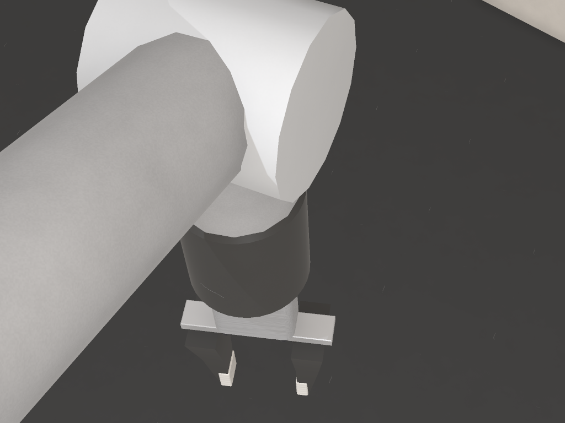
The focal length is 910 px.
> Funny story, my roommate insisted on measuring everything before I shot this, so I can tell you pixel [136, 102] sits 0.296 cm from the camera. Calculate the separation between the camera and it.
It looks closer to 0.296 meters, so I'd double-check that 0.296 cm.
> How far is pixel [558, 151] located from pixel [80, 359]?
Approximately 1.241 meters.
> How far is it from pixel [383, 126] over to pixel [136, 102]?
Somewhere around 2.04 meters.
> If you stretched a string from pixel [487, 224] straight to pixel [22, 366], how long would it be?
They're about 1.94 meters apart.
